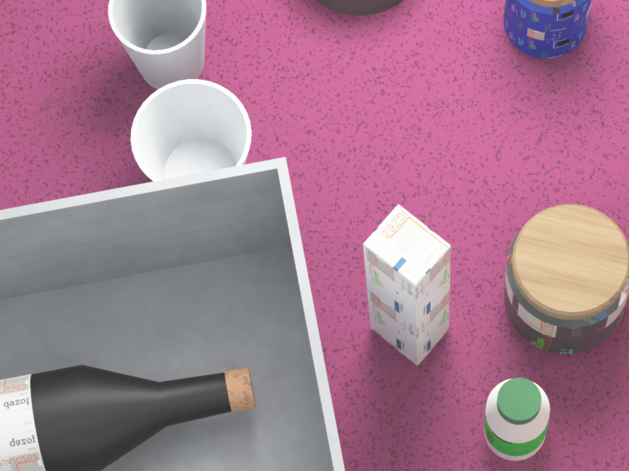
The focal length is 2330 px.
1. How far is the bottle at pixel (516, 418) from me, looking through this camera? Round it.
About 5 ft
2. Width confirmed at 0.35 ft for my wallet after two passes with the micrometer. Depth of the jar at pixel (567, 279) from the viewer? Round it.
About 5 ft
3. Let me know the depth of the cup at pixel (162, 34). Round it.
About 6 ft
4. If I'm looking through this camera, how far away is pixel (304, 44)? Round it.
About 6 ft
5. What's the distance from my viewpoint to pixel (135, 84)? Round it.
About 6 ft
